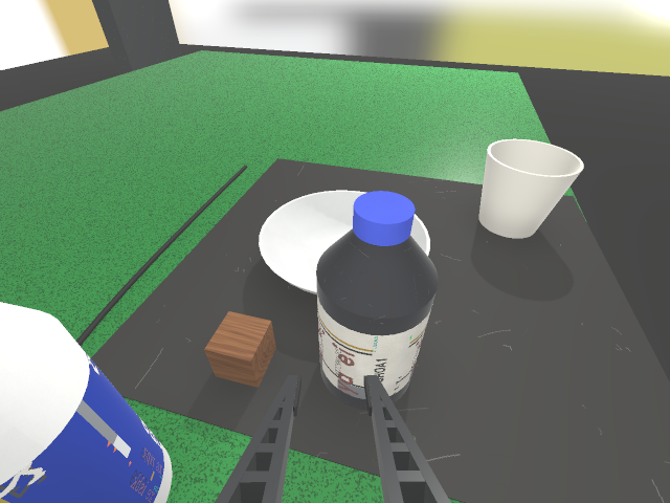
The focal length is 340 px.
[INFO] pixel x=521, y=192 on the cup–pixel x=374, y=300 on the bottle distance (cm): 25
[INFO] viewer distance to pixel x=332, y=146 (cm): 57.3
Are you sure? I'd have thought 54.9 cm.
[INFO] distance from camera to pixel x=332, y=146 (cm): 57.3
